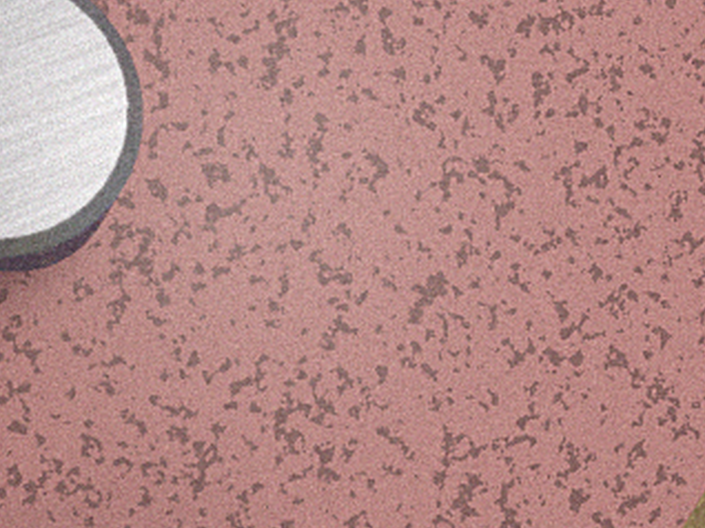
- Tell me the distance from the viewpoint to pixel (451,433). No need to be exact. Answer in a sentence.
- That's 38 cm.
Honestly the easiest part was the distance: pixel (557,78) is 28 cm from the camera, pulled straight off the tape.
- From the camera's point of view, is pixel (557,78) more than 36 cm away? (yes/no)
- No.
